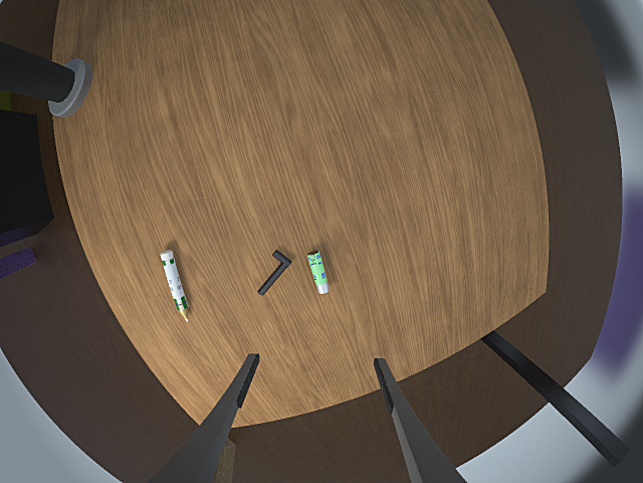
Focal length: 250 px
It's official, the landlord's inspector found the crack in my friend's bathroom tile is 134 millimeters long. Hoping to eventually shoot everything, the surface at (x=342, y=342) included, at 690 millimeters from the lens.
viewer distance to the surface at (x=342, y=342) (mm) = 329
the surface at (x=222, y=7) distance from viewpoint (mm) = 203
